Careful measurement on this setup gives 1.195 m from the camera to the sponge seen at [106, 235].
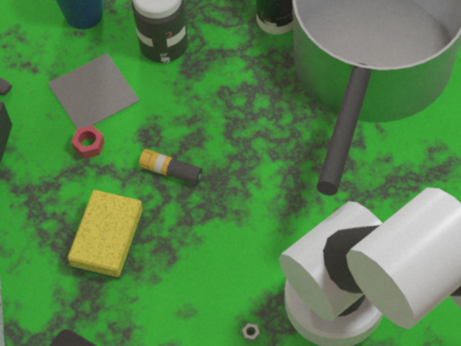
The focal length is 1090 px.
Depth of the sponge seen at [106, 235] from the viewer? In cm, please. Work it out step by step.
Distance from the camera ~ 119.5 cm (your figure)
So the depth is 119.5 cm.
